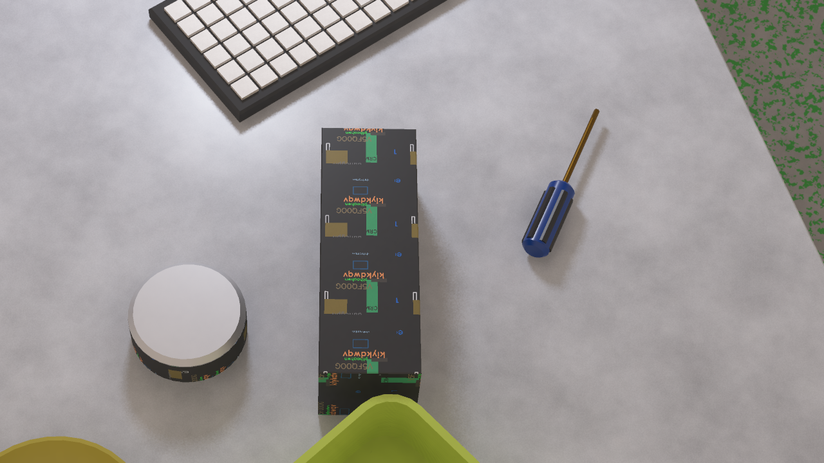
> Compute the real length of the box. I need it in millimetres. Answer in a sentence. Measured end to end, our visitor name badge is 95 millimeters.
Along its longest axis, the box measures 207 millimeters.
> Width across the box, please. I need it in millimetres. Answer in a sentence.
The box measures 70 millimeters across.
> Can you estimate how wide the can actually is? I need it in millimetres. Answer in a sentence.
The can measures 85 millimeters across.
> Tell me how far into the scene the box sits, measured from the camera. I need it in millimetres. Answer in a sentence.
Relative to the camera, the box sits at a depth of 1157 millimeters.
